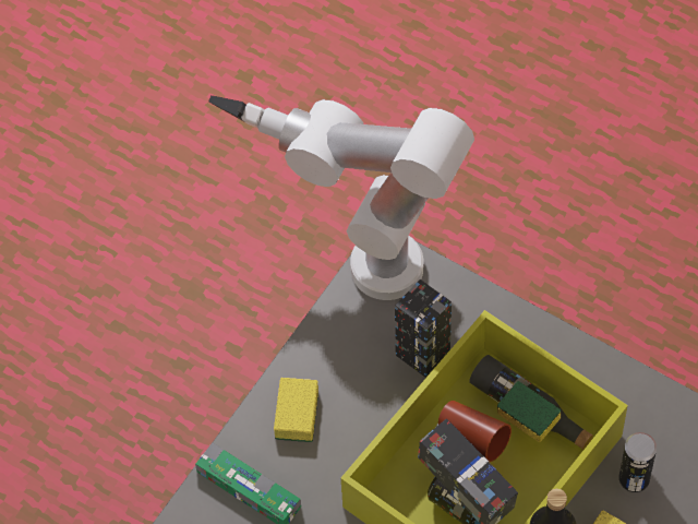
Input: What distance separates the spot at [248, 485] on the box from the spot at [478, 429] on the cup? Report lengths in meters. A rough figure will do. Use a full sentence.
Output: The straight-line distance between the spot at [248, 485] on the box and the spot at [478, 429] on the cup is 0.4 metres.
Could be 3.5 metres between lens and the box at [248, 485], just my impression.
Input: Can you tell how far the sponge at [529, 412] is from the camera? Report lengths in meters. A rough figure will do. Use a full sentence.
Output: The camera is separated from the sponge at [529, 412] by 3.8 metres.
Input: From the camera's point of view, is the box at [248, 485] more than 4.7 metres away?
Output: no
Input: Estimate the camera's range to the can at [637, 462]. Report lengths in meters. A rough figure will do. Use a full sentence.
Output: The can at [637, 462] sits 3.7 metres from the camera.
